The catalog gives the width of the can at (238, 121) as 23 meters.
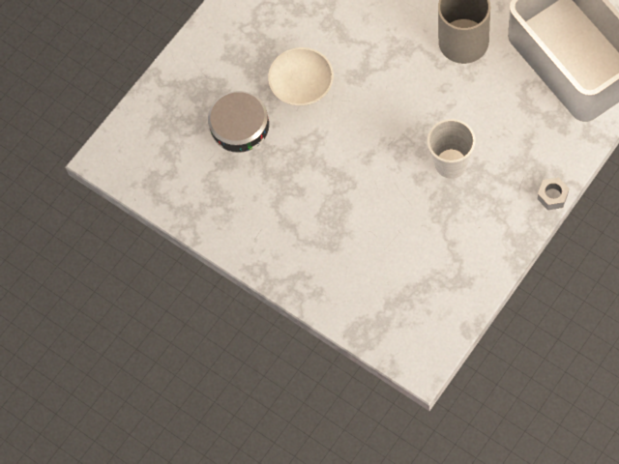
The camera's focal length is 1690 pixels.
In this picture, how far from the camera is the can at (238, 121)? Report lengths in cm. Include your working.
23 meters can't be right, so I'll go by the picture.
Actual span ≈ 8.2 cm
Edge pixels: (210, 128), (267, 114)
Span in pixels = √((267 − 210)² + (128 − 114)²) = 59 px
Depth = focal length × actual span / span in pixels = 1690 × 8.2 / 59 = 234.9 cm
